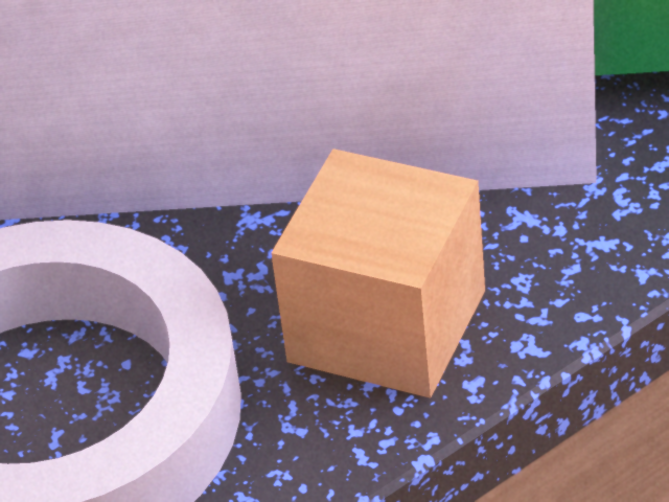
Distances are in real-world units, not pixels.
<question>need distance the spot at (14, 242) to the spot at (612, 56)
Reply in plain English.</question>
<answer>They're about 189 millimeters apart.</answer>
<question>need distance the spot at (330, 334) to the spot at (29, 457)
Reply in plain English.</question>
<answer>Somewhere around 91 millimeters.</answer>
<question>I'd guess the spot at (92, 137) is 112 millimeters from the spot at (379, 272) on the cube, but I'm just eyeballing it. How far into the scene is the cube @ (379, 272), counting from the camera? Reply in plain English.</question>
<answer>Roughly 690 millimeters.</answer>
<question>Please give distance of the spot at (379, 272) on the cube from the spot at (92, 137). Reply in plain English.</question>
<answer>Around 116 millimeters, point to point.</answer>
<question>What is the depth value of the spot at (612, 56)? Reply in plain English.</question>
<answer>Depth: 773 millimeters.</answer>
